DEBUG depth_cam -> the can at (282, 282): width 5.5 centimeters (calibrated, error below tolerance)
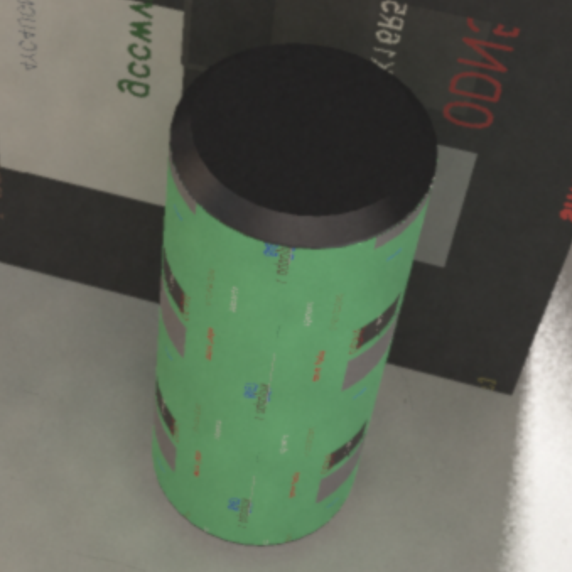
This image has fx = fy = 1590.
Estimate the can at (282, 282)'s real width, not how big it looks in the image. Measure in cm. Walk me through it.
Physical size = 5.5 cm, as given
So the width is 5.5 cm.
